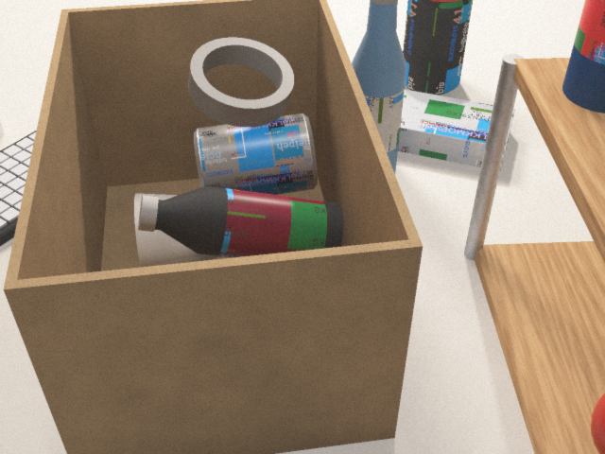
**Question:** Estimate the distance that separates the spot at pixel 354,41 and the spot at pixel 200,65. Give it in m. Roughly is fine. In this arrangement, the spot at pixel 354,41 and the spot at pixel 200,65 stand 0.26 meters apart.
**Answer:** 0.26

